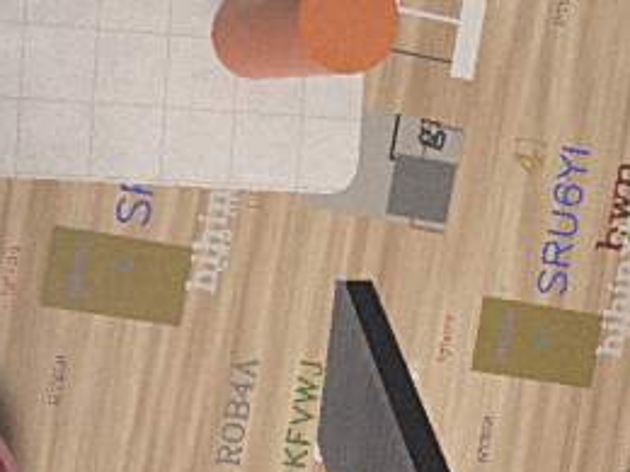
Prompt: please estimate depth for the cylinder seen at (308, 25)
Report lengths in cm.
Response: The z-distance from the camera to the cylinder seen at (308, 25) is 35.3 centimeters.

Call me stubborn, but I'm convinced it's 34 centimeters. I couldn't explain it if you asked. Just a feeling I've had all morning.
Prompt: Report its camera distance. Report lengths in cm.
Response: The scene depth at the cylinder seen at (308, 25) is 35.3 centimeters.

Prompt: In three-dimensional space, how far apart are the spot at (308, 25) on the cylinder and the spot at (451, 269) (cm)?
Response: Measured in 3D, the distance from the spot at (308, 25) on the cylinder to the spot at (451, 269) is 14.1 centimeters.

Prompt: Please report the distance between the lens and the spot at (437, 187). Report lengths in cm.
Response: The spot at (437, 187) sits 46.1 centimeters from the camera.

